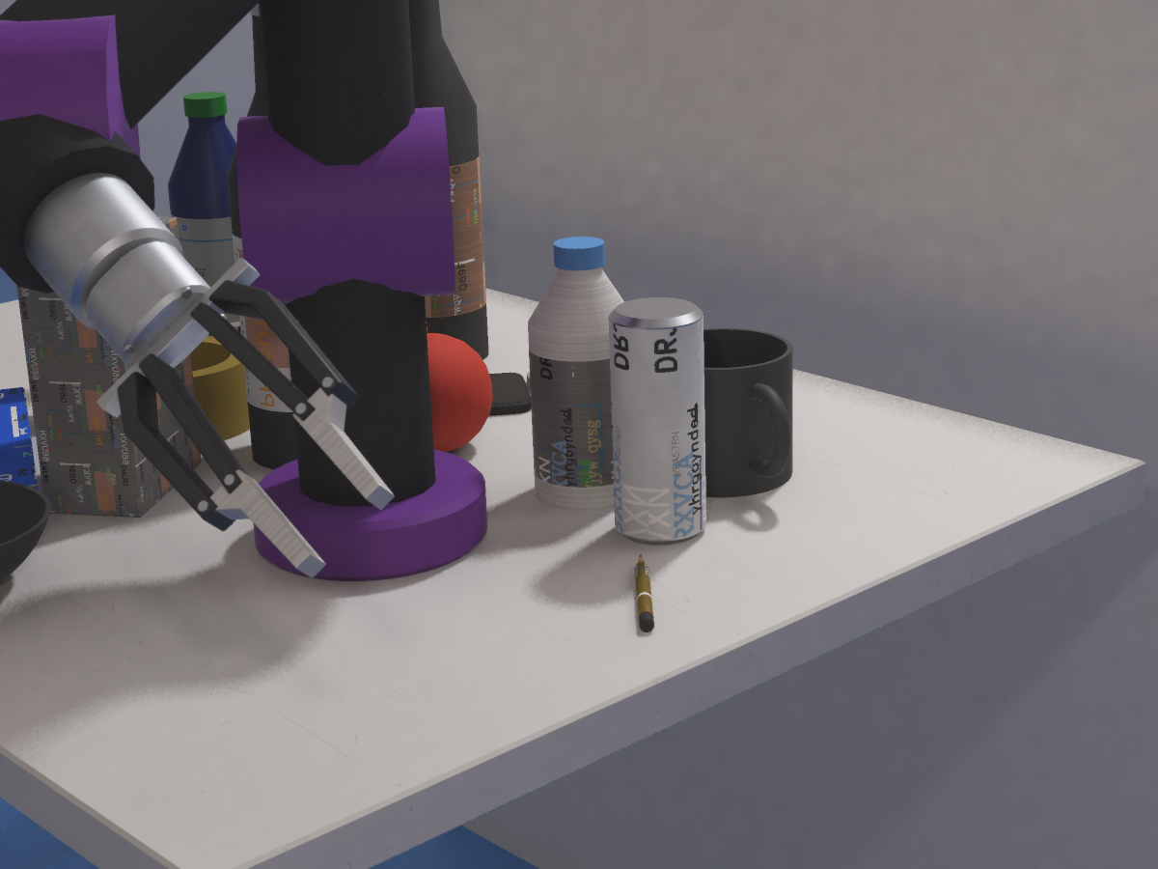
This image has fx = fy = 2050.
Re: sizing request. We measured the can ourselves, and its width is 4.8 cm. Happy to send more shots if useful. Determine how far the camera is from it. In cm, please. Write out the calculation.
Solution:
Real span = 4.8 cm (from the question)
Opposite edges: (612, 422), (703, 420)
Span in the image = √((703 - 612)² + (422 - 420)²) = 91 px
Depth = focal length × real span / span in the image = 2050 × 4.8 / 91 = 108.1 cm
